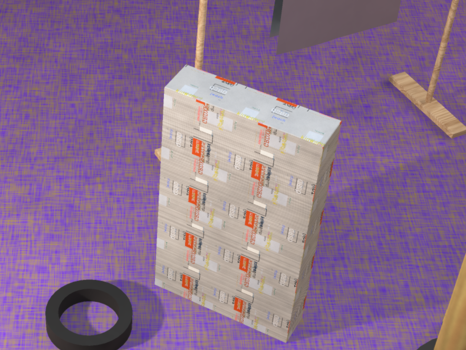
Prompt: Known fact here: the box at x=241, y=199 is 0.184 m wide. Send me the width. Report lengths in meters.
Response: 0.184

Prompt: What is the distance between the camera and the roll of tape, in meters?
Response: 1.208

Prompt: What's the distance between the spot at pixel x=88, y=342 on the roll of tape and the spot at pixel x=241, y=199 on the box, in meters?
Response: 0.243

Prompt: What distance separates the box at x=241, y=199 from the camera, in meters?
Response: 1.134

